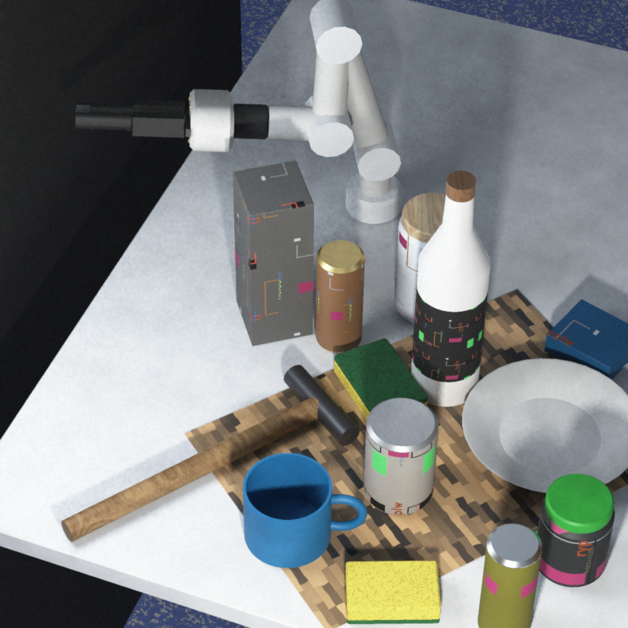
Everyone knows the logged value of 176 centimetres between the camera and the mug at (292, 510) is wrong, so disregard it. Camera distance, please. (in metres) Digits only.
2
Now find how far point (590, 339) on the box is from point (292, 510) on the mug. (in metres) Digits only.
0.41
